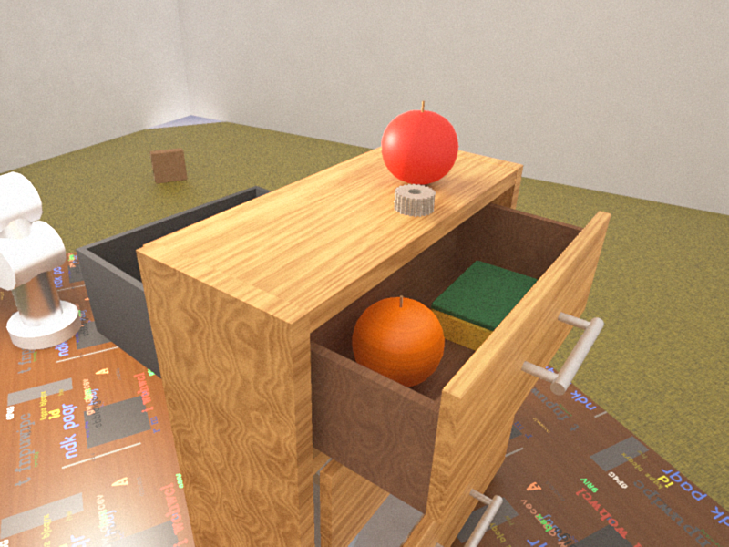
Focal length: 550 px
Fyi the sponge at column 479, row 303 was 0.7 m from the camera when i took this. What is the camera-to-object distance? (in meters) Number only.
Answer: 0.7
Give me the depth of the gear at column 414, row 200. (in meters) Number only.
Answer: 0.612
